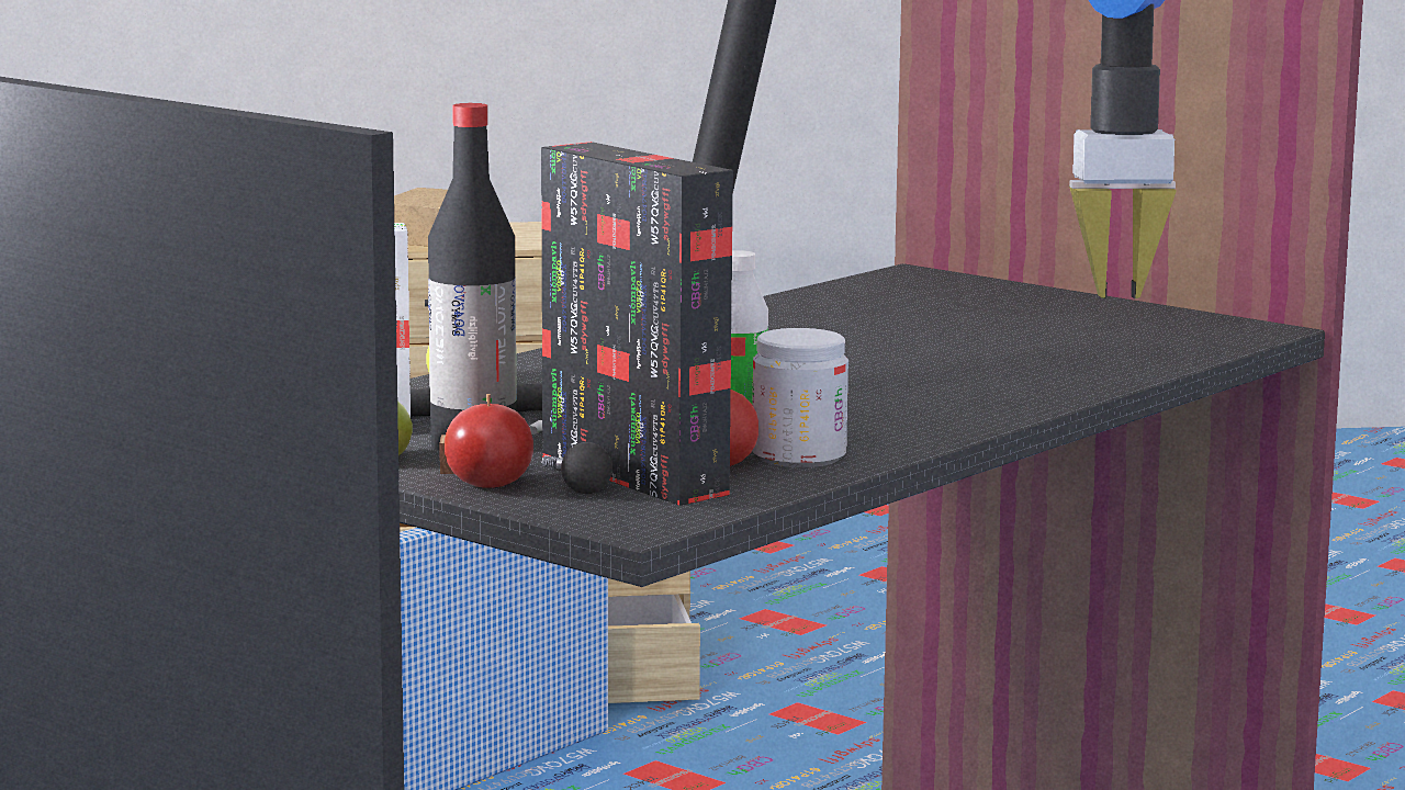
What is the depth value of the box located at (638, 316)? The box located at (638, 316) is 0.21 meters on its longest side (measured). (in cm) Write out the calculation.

True span = 21.0 cm (as stated)
Opposite edges: (637, 151), (637, 489)
Span in pixels = 489 - 151 = 338 px
Focal length ≈ 2830 px
Depth = focal length · true span / span in pixels = 2830 · 21.0 / 338 = 175.8 cm
